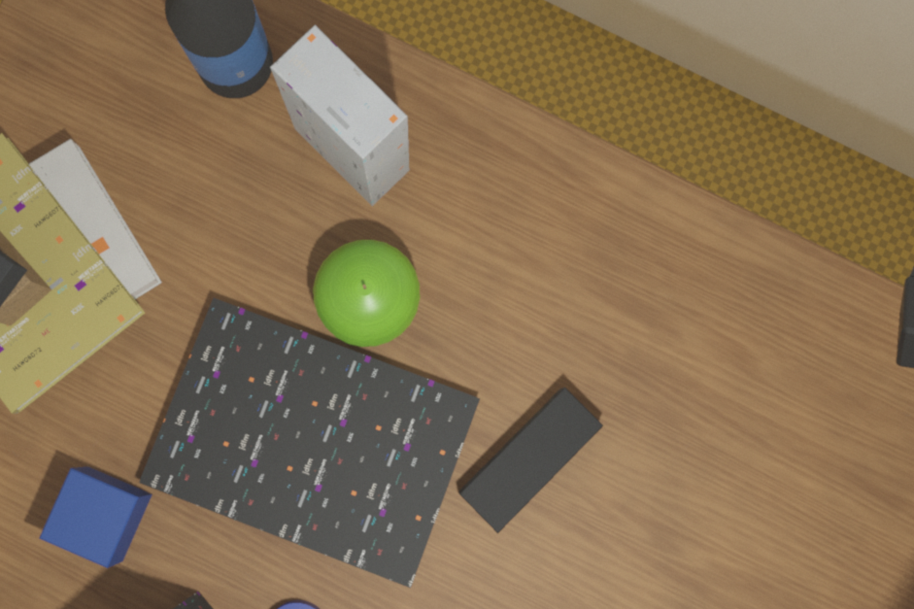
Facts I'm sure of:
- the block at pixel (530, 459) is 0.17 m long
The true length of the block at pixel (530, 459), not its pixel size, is 0.17 m.
